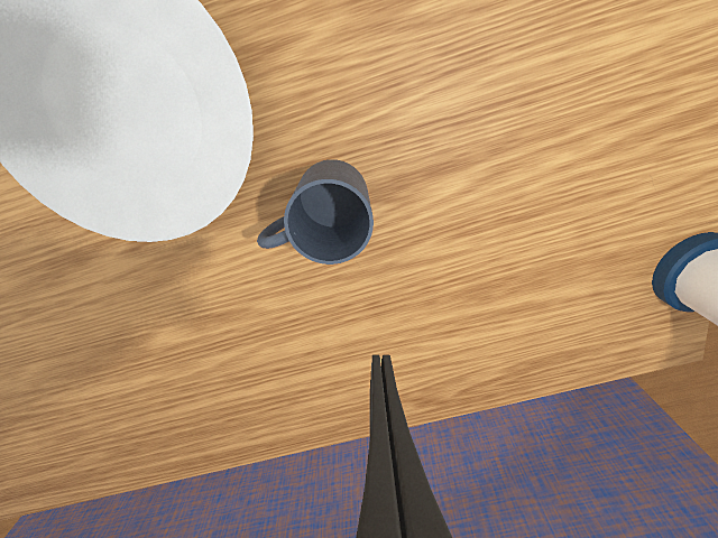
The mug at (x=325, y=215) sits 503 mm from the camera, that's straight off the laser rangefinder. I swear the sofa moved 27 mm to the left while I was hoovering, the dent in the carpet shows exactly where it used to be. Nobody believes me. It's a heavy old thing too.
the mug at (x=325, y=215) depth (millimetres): 503
